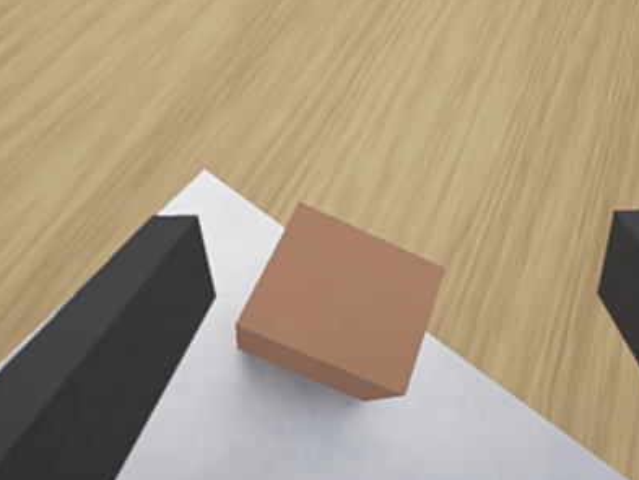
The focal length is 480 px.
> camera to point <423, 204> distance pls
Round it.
28 centimeters.
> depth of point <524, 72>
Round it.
33 centimeters.
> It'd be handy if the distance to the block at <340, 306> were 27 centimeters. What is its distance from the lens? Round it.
18 centimeters.
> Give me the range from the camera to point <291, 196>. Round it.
27 centimeters.
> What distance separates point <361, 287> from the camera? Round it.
19 centimeters.
